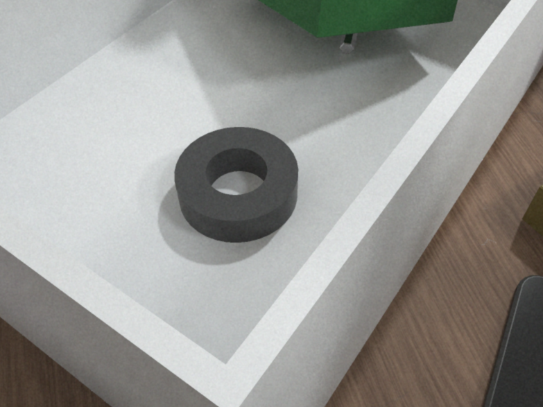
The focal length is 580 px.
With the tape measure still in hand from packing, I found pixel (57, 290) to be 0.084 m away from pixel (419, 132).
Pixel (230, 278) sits 0.209 m from the camera.
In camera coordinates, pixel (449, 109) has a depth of 0.137 m.
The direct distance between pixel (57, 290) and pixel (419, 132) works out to 0.084 m.
